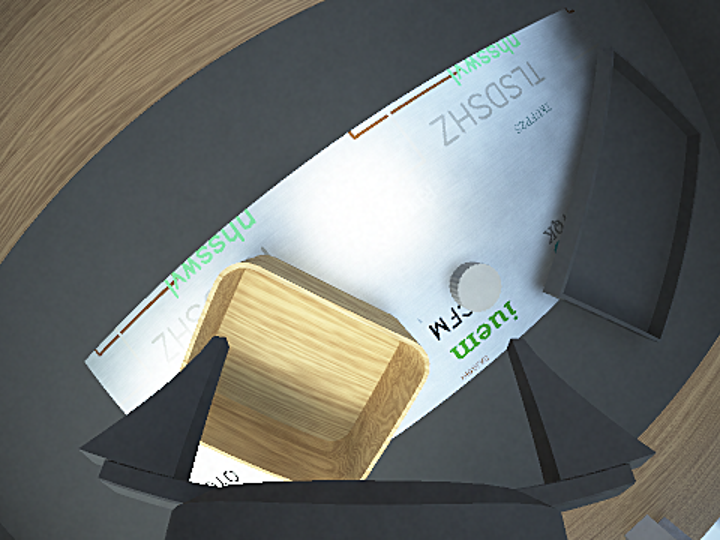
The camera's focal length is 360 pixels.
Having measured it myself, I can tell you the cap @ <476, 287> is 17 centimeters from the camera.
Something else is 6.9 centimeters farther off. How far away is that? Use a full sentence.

It works out to 23.9 centimeters.

